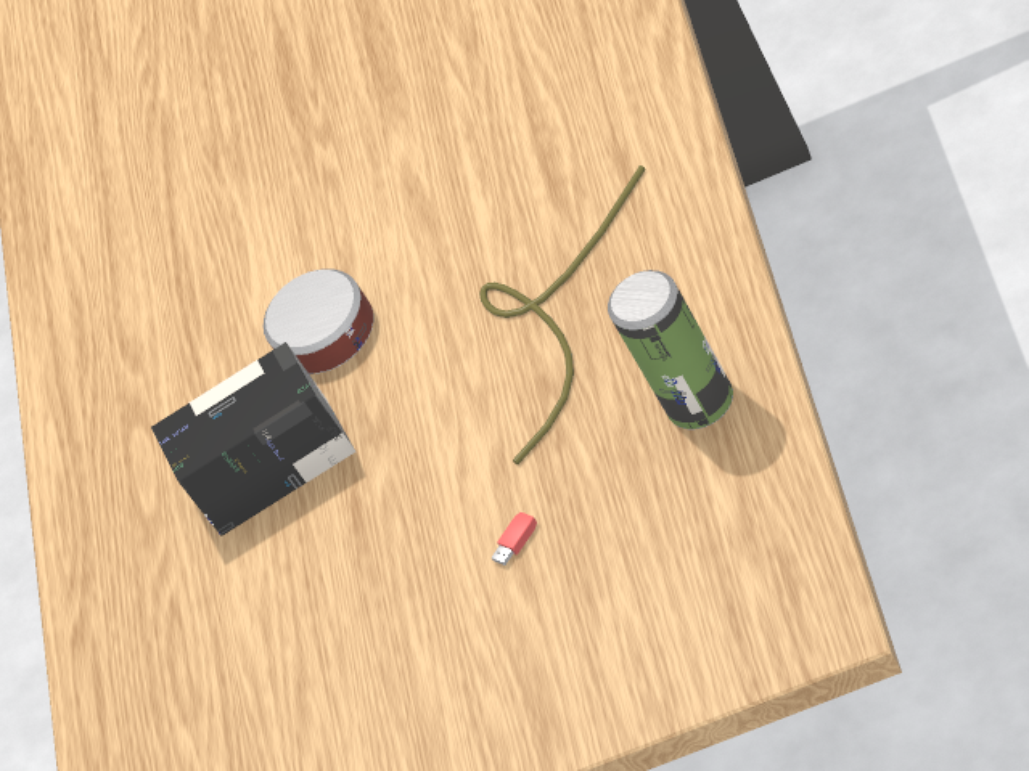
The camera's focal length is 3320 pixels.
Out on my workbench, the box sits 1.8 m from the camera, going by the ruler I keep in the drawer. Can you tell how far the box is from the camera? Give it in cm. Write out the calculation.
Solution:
Depth = 180.0 cm (from the question)
Answer: 180.0 cm
